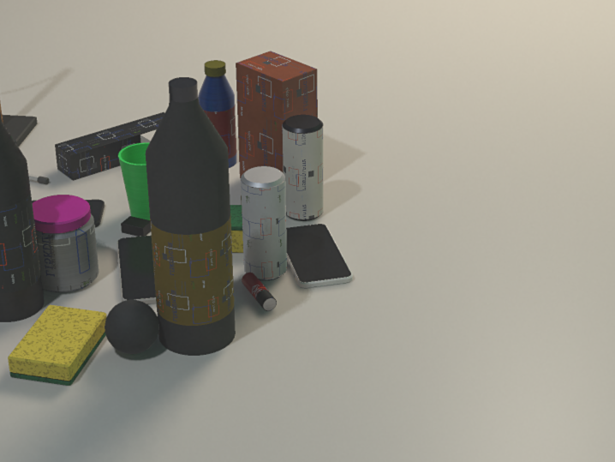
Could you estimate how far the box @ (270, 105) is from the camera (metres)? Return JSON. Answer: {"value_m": 1.76}
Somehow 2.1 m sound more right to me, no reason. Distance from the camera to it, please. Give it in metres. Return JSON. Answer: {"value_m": 1.76}
